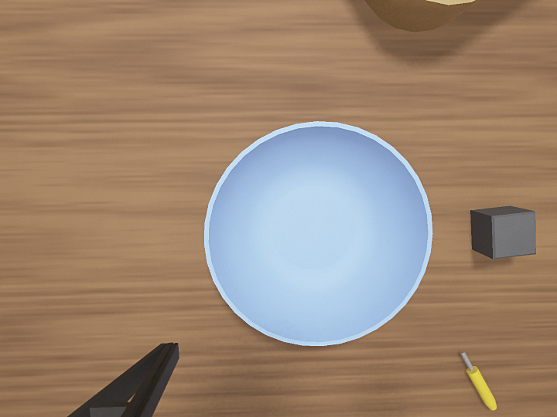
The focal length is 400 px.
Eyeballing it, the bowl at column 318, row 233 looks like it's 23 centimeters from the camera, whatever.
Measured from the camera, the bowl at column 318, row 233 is 30.3 centimeters away.
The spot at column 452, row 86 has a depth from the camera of 29.5 centimeters.
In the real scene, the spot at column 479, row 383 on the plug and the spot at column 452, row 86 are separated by 23.6 centimeters, point to point.
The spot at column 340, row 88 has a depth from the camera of 29.2 centimeters.
